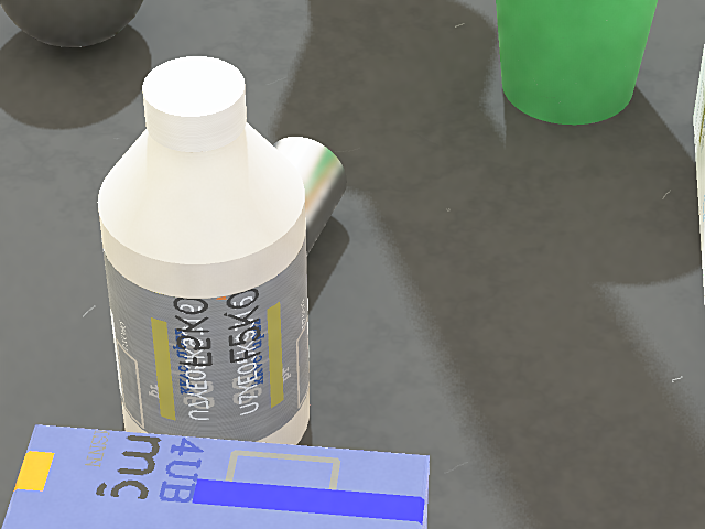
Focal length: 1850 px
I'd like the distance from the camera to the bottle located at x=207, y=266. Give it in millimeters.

547

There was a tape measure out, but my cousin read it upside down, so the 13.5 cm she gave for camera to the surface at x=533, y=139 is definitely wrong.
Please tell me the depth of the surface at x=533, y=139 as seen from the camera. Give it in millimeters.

748

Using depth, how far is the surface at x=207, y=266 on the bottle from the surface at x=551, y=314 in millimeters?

169

